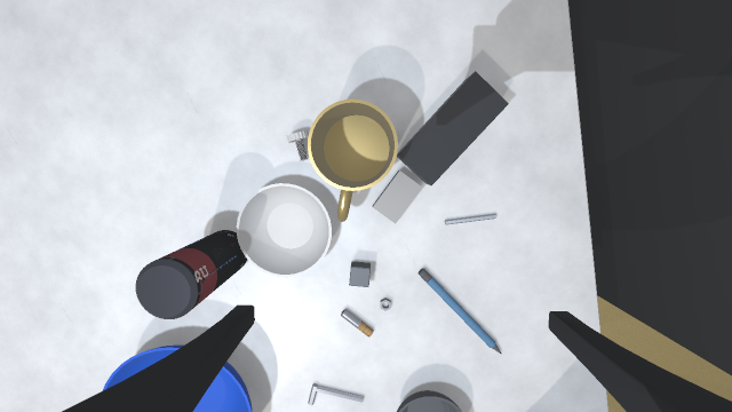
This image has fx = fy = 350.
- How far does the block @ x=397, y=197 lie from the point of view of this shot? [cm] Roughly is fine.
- 40 cm
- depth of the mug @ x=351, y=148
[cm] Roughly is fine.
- 41 cm
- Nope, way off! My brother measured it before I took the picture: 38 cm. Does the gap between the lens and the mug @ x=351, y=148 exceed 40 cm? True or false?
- false
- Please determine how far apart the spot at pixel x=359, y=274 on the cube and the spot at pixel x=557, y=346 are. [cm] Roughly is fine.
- 25 cm
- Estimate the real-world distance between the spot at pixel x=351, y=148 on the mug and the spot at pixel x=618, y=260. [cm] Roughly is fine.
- 62 cm
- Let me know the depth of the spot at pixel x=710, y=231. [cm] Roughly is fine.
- 49 cm
